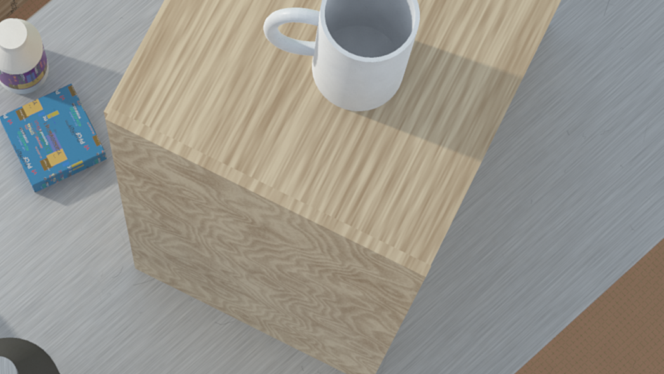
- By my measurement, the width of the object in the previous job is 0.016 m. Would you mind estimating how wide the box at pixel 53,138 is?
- 0.08 m.
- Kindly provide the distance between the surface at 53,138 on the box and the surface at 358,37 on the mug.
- 0.56 m.
